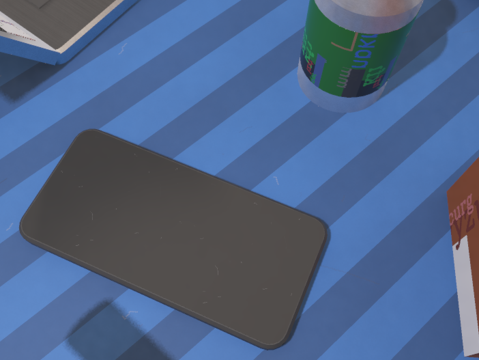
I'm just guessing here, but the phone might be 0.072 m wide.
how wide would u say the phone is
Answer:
0.069 m
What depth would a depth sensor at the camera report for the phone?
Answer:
0.244 m
